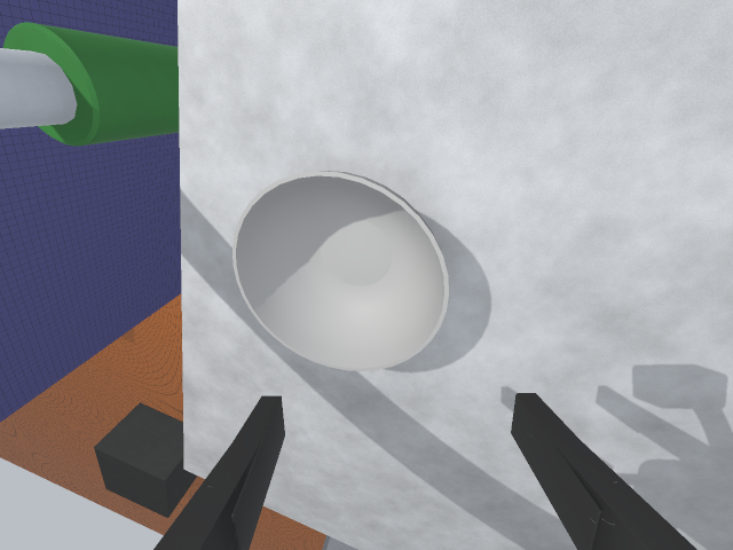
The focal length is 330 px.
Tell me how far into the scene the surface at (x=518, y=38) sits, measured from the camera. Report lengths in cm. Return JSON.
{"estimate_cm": 19.8}

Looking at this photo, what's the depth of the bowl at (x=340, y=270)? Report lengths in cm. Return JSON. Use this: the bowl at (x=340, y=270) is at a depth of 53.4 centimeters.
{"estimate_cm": 53.4}

